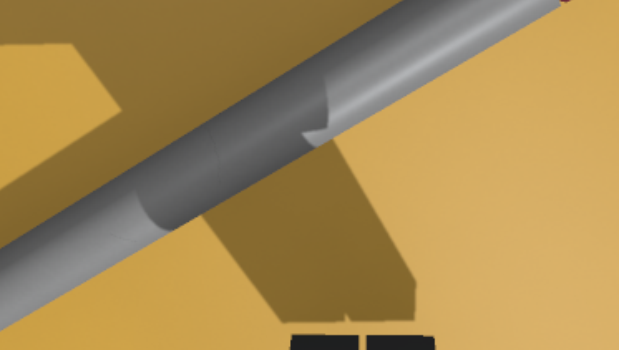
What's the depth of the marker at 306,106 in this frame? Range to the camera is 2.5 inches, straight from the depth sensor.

According to the information above, 2.5 inches.

